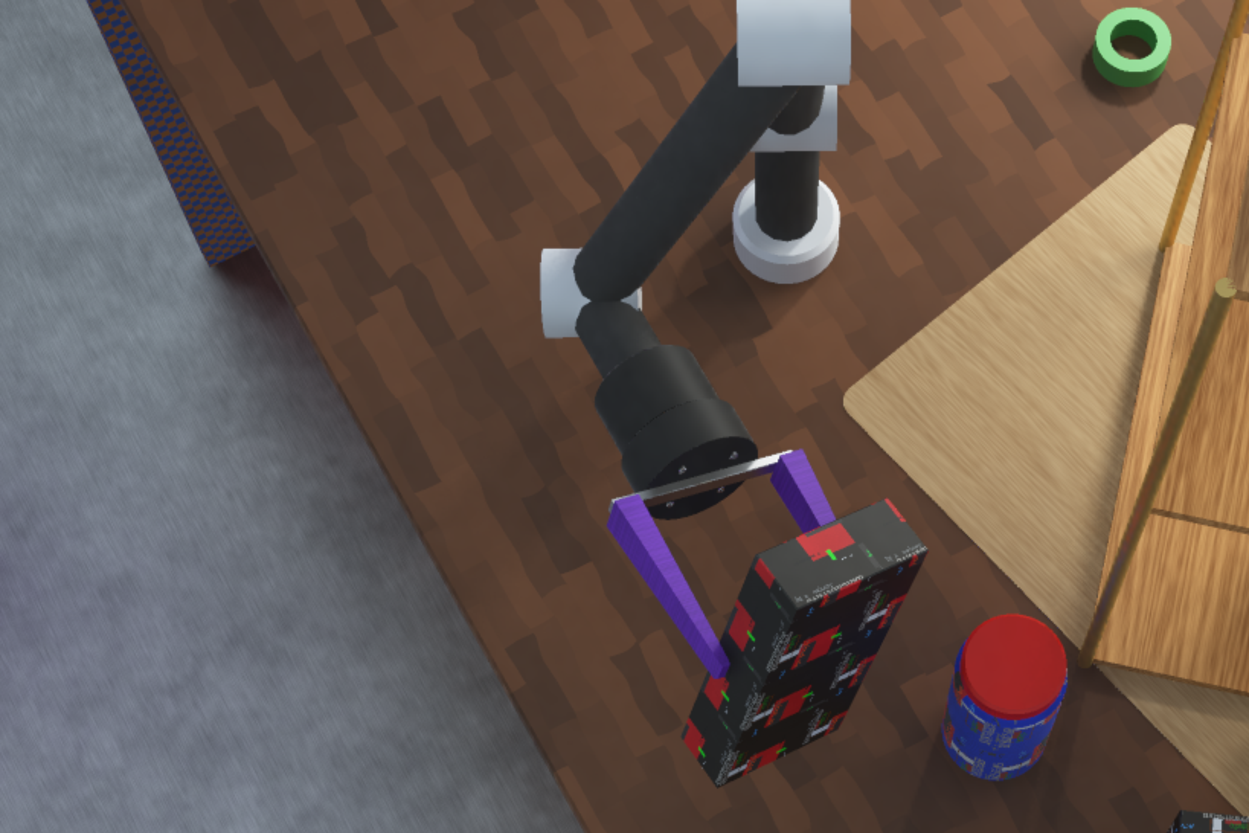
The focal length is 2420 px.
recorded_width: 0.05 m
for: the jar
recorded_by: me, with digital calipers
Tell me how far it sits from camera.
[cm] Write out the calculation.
Real span ≈ 5.0 cm (from the question)
Edge pixels: (950, 683), (1058, 710)
Span in pixels = √((1058 − 950)² + (710 − 683)²) = 111 px
Depth = focal length × real span ÷ span in pixels = 2420 × 5.0 ÷ 111 = 109.0 cm
